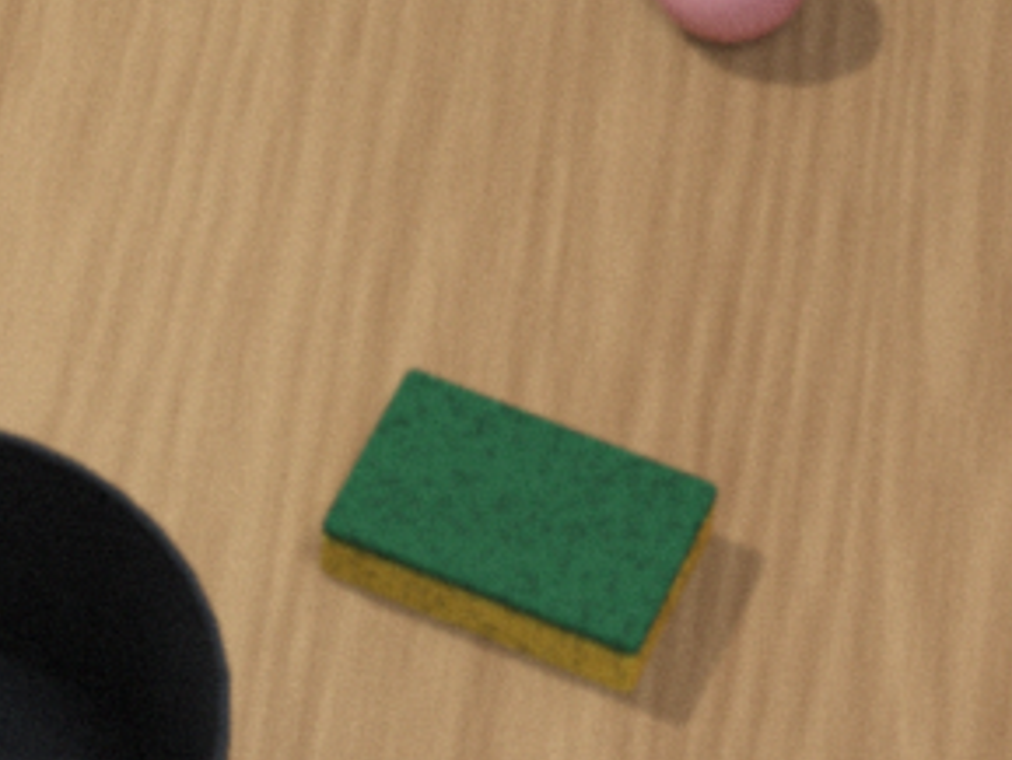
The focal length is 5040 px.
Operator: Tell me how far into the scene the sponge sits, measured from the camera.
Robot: 1.56 m
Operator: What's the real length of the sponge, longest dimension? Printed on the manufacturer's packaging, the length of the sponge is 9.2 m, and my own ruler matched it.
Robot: About 0.11 m, going by the photo. Is 9.2 m a typo?
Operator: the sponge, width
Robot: 0.07 m
